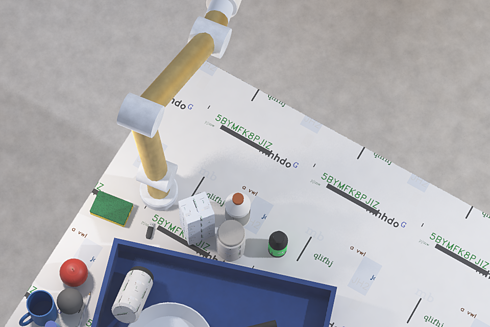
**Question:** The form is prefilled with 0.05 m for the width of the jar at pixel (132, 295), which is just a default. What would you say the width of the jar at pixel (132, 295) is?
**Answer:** 0.07 m.

